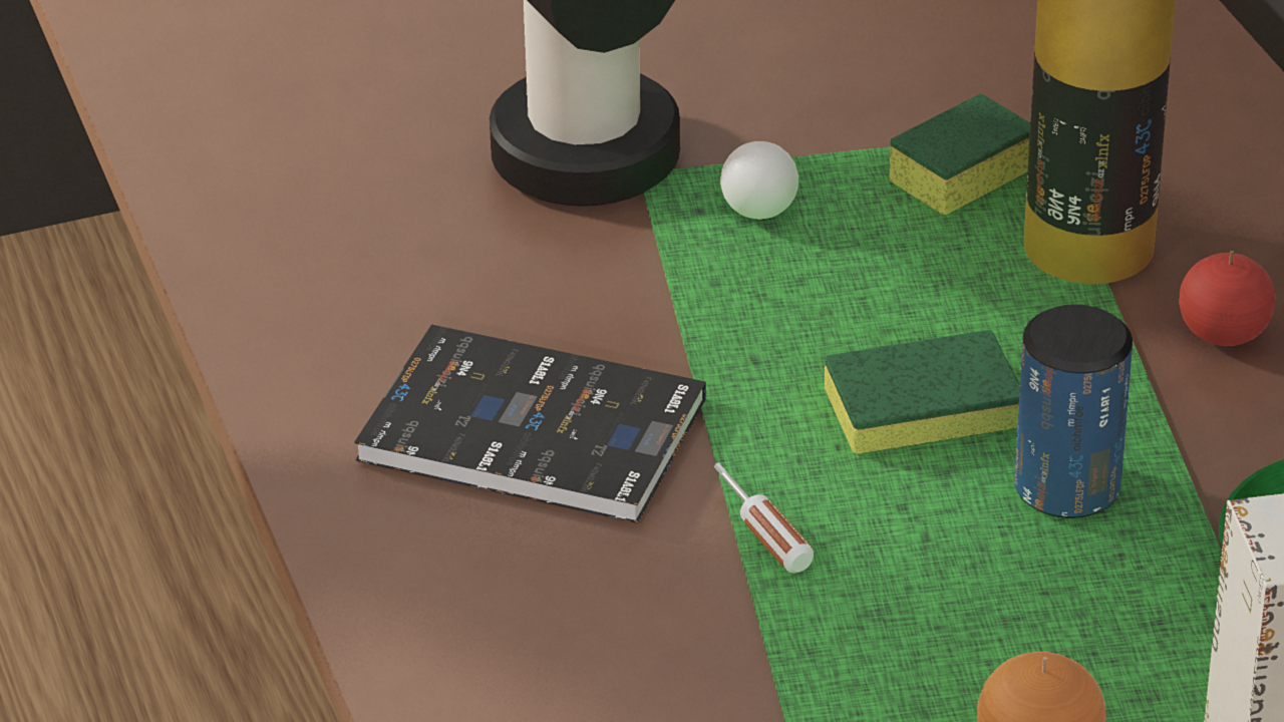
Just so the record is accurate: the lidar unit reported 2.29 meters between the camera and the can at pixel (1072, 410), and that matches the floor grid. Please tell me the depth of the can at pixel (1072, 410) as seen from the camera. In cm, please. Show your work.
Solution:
Depth = 229.0 cm (as stated)
No estimate is needed, so the answer is 229.0 cm.
